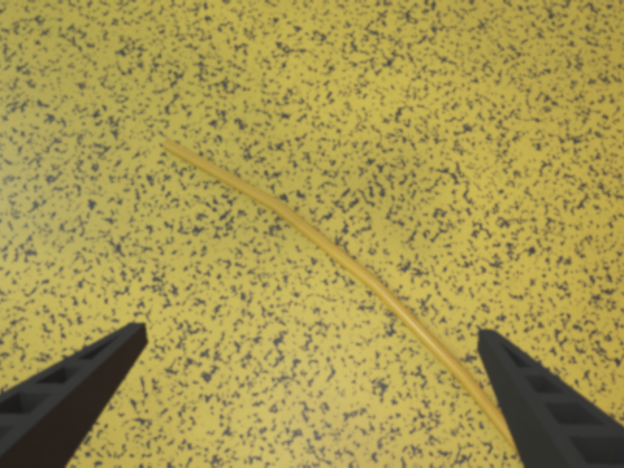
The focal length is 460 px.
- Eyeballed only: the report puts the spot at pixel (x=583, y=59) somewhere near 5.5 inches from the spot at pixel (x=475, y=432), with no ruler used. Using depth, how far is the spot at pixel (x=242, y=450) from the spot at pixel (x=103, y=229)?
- About 3.9 inches apart.
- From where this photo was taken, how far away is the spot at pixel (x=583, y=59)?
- It's roughly 7.9 inches from the lens.
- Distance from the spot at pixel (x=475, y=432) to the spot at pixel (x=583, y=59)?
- Around 6.6 inches, point to point.
